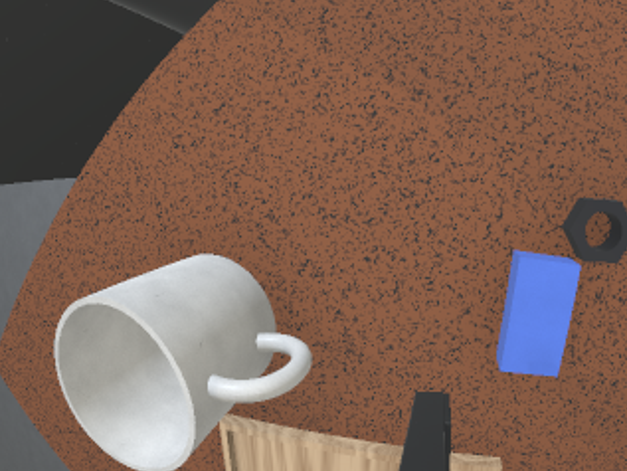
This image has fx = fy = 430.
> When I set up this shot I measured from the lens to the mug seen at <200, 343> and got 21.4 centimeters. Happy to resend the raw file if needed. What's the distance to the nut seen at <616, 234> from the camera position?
That's 21.3 centimeters.
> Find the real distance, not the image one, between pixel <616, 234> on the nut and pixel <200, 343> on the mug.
24.5 centimeters
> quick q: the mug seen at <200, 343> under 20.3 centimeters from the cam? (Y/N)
N
